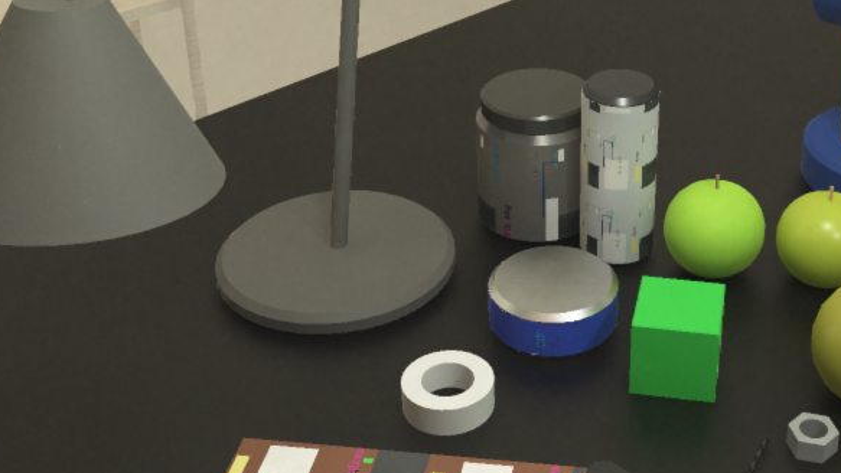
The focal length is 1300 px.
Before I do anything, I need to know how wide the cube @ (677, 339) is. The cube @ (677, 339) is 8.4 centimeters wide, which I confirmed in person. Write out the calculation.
True size ≈ 8.4 cm (from the question)
No estimate is needed, so the answer is 8.4 cm.
